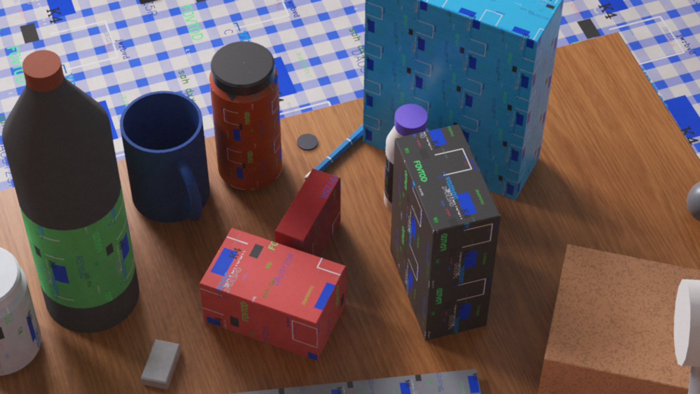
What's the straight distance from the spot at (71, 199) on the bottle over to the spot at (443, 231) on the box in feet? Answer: 1 ft
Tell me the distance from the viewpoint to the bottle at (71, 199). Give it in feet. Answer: 4.1 ft
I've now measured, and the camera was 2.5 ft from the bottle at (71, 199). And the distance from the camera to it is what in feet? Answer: 2.5 ft
